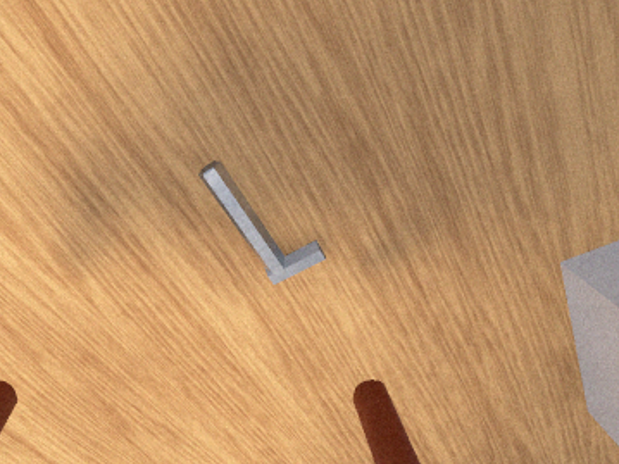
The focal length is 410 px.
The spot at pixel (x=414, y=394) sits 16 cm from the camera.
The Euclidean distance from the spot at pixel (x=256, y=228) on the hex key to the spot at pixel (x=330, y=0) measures 5.5 cm.
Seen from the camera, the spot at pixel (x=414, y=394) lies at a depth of 16 cm.
